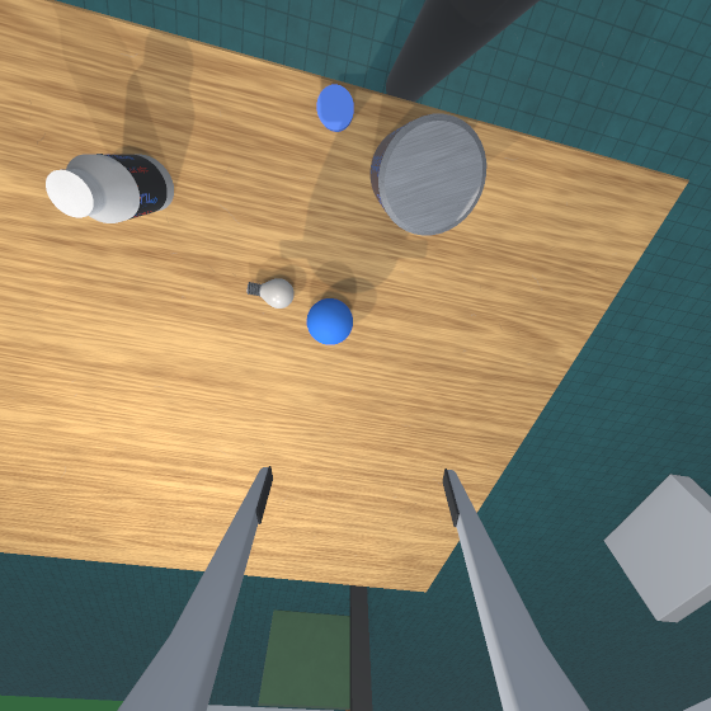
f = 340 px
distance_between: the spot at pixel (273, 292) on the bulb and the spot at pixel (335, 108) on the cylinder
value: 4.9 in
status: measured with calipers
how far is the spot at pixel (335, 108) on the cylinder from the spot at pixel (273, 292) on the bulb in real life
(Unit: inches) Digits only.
4.9
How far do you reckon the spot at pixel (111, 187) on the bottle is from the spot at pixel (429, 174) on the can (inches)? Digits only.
6.7
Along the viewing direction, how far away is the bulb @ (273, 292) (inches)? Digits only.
10.1
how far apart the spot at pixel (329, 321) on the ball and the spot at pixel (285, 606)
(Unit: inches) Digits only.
74.5
